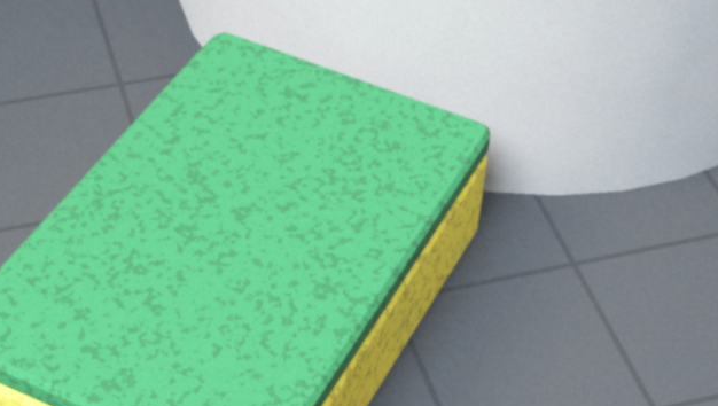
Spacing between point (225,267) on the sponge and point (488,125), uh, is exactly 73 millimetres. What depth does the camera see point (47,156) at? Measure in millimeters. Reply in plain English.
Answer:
343 millimetres.
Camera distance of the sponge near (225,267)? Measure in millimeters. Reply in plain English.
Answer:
Depth: 283 millimetres.
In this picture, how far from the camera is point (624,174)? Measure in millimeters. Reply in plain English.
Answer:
That's 341 millimetres.
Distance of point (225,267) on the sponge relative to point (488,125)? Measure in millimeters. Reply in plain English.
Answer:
Using the given value, 73 millimetres.
